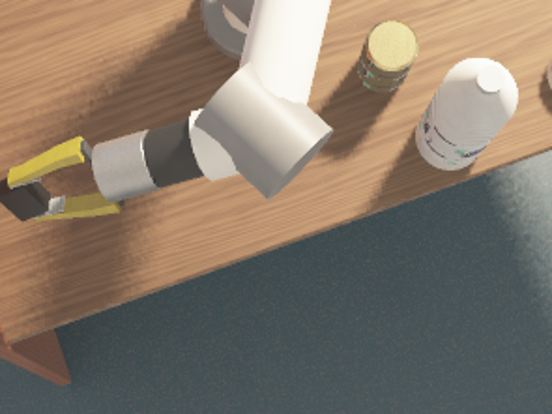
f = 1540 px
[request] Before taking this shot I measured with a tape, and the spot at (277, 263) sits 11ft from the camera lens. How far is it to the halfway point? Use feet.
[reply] 5.5ft
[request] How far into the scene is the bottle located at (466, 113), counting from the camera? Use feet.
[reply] about 6.8ft
